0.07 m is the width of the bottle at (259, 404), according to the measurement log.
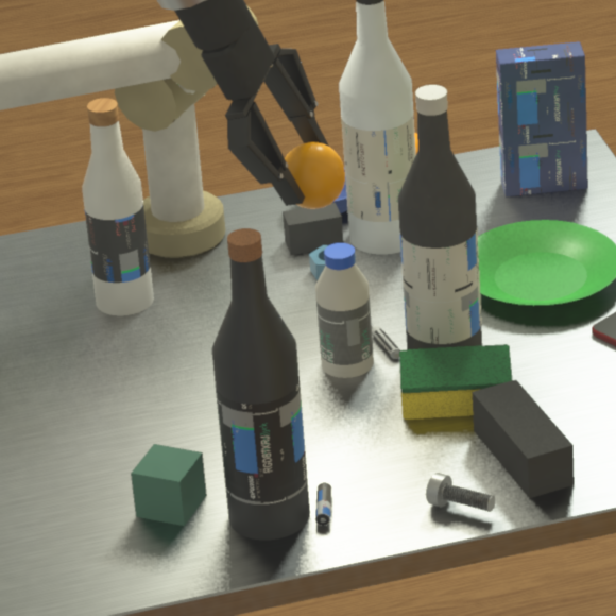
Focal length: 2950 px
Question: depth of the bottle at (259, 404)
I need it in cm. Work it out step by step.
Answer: Real size = 7.0 cm (your figure)
Edges: (216, 388), (299, 379)
Apparent size = sqrt((299 - 216)^2 + (388 - 379)^2) = 83 px
Distance from the camera = focal length * real size / apparent size = 2950 * 7.0 / 83 = 248.8 cm
